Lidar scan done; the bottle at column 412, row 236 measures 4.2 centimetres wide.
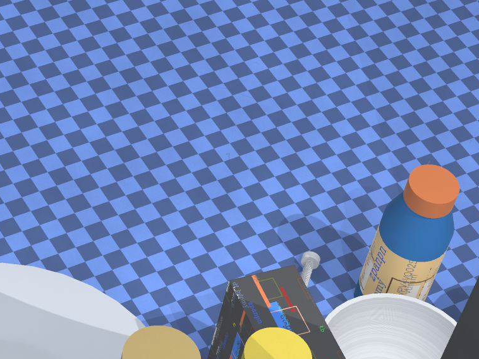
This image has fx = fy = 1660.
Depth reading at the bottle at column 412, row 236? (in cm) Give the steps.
True size ≈ 4.2 cm (your figure)
Opposite edges: (378, 225), (445, 251)
Apparent size = √((445 - 378)² + (251 - 225)²) = 72 px
Depth = focal length · true size / apparent size = 1660 · 4.2 / 72 = 96.8 cm
